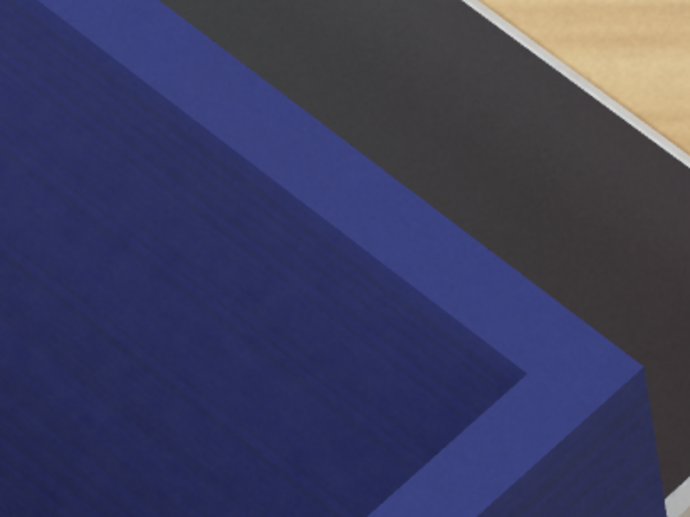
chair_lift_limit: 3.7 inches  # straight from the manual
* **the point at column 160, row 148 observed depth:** 36 inches
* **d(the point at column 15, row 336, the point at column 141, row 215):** 2 inches
